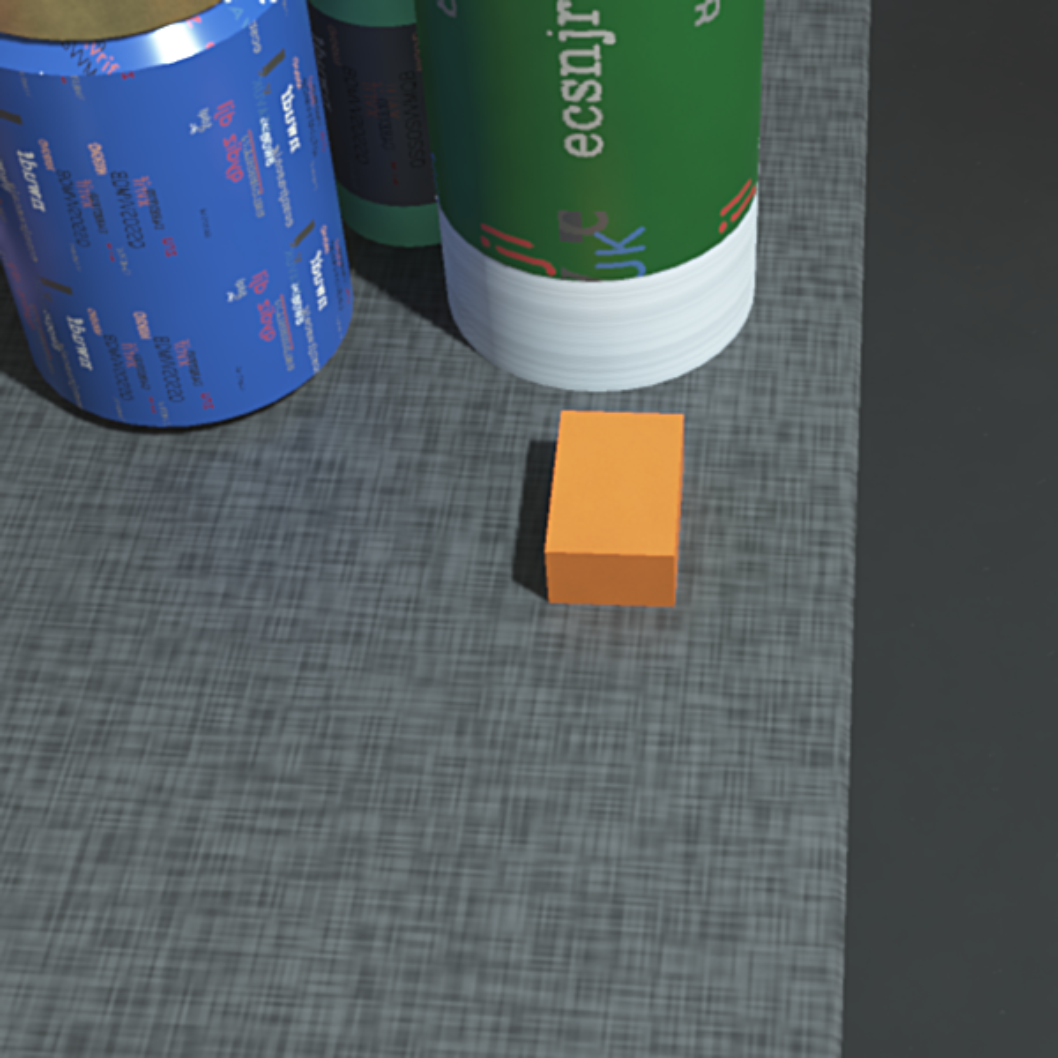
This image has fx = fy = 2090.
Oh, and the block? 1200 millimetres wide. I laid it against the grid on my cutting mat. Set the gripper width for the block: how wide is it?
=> Roughly 32 millimetres. The 1200 millimetres figure must have the wrong number or unit.
